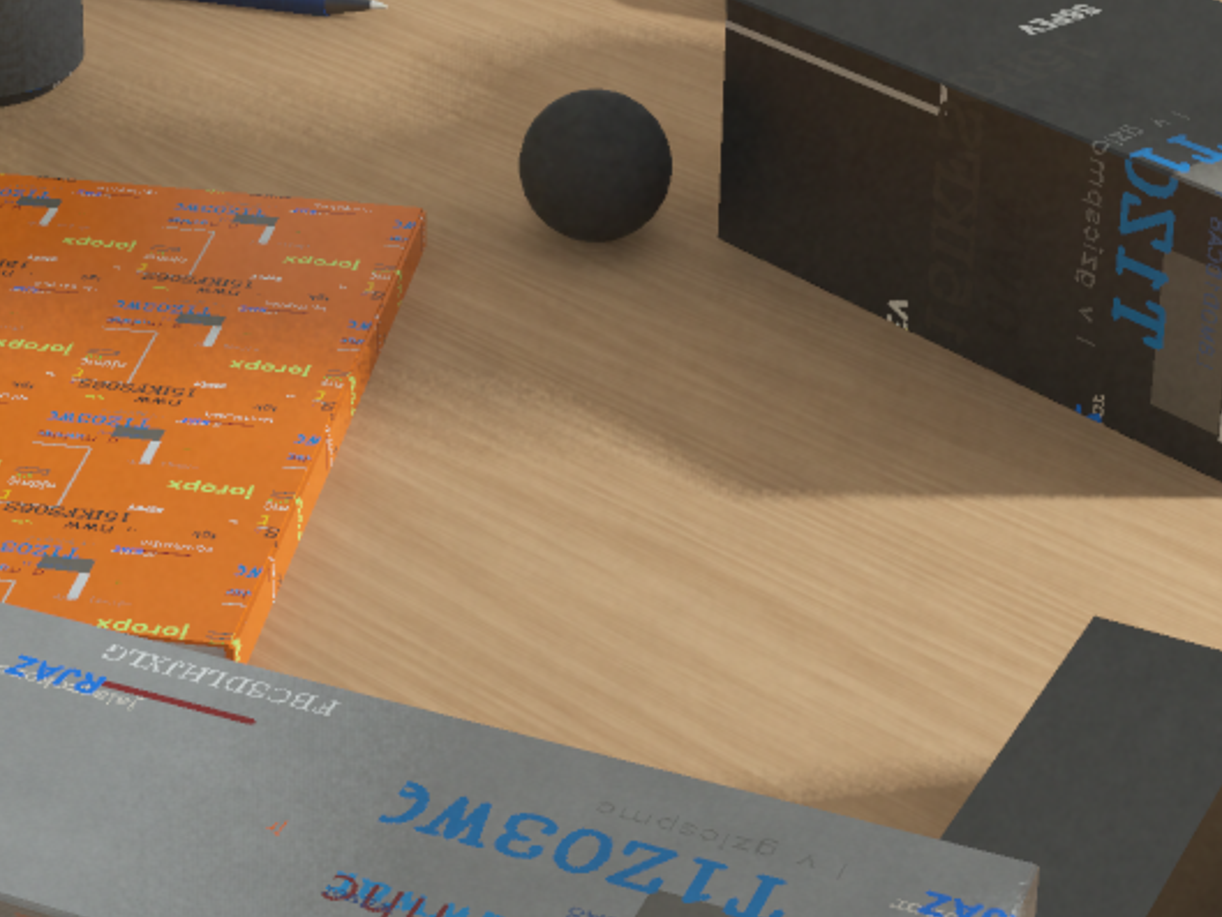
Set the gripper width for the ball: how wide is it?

About 0.038 m.

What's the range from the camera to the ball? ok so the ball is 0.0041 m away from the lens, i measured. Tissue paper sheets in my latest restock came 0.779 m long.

0.0041 m can't be right. It looks like about 0.844 m.

